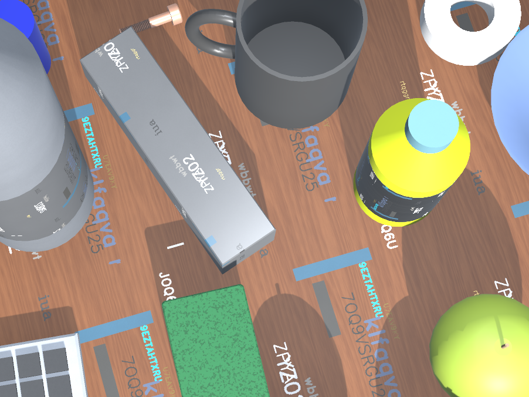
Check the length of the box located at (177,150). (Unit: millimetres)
186 millimeters.
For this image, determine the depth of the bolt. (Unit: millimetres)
832 millimeters.
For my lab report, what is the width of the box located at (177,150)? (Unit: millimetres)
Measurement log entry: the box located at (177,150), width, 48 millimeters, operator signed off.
48 millimeters.
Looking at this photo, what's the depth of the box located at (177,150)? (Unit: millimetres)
785 millimeters.
